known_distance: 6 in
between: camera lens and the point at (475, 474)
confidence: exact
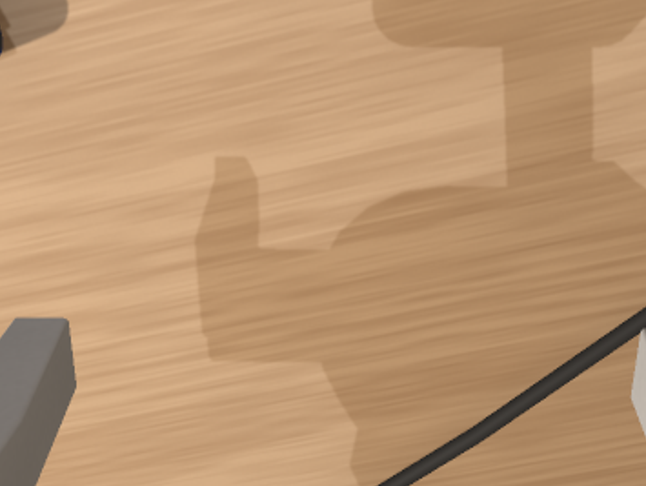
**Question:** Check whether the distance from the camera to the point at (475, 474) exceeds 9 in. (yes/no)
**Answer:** No

